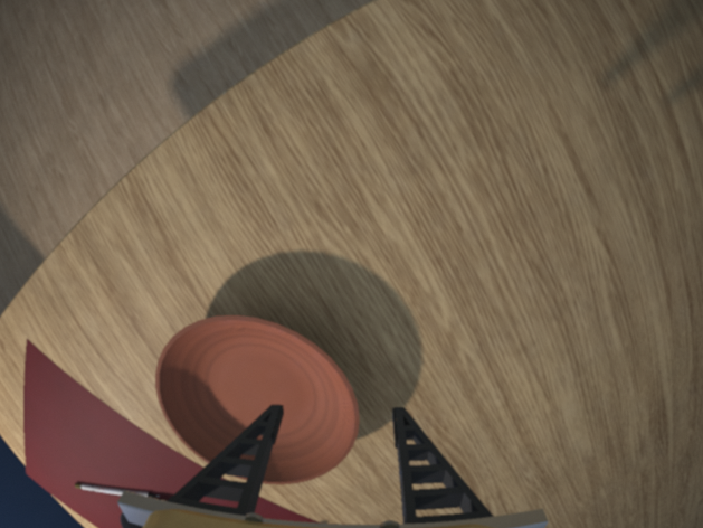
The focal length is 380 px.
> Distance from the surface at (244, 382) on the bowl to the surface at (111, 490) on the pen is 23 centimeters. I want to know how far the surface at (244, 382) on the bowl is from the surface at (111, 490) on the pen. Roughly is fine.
23 centimeters
